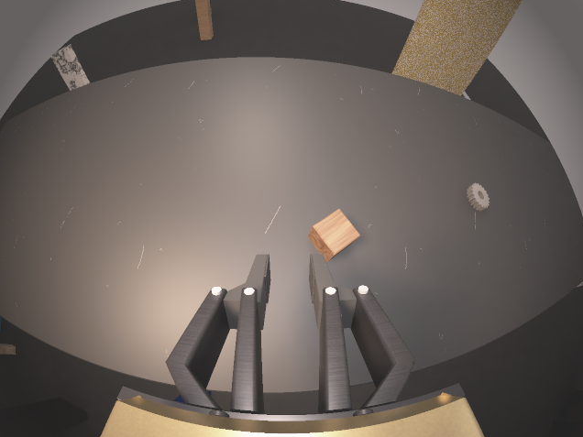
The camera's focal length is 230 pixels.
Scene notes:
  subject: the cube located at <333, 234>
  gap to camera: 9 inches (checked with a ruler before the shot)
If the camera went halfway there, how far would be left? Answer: That comes to 4.5 inches.
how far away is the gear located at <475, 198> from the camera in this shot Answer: That's 11.8 inches.
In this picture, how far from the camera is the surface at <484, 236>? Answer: 11.4 inches from the camera.
